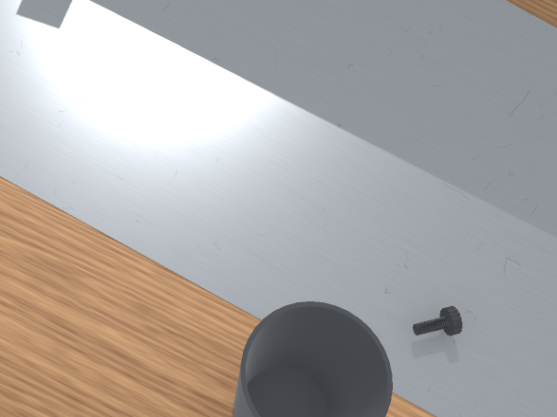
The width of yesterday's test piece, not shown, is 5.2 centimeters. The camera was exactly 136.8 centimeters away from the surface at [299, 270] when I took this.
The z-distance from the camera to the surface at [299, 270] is 136.8 centimeters.
